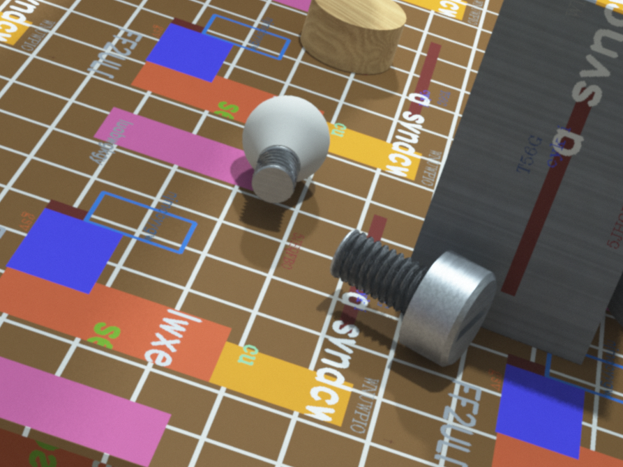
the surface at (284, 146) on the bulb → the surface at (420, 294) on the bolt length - 10 centimeters
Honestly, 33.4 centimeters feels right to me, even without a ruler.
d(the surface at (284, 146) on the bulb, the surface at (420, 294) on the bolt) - 10 centimeters
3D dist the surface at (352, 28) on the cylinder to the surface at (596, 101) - 21.3 centimeters
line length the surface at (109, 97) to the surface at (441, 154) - 14.6 centimeters
